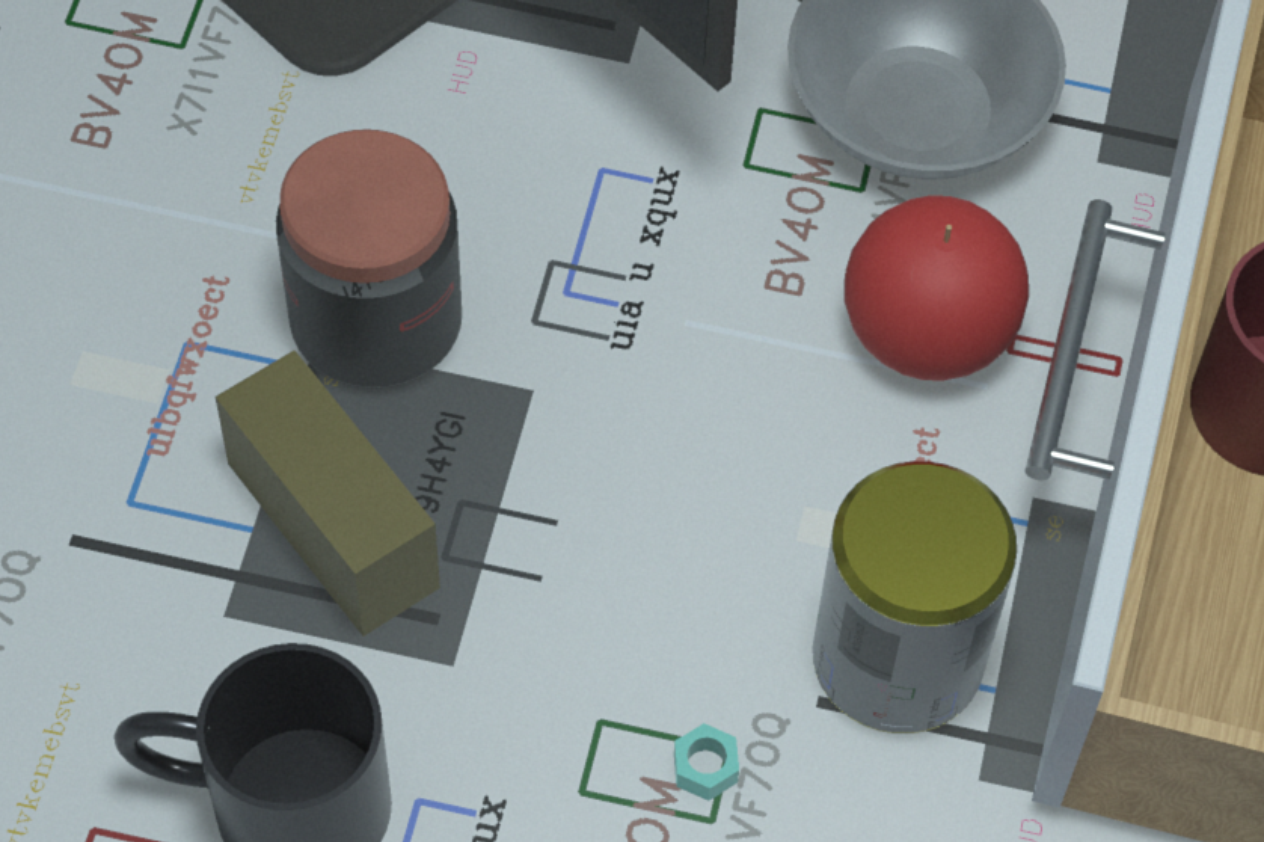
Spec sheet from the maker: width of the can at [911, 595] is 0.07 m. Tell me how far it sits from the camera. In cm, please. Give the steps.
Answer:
Physical size ≈ 7.0 cm, as given
Edge pixels: (824, 582), (1001, 613)
Size in the image = √((1001 - 824)² + (613 - 582)²) = 180 px
Focal length ≈ 2980 px
Distance from the camera = focal length · physical size / size in the image = 2980 · 7.0 / 180 = 115.9 cm
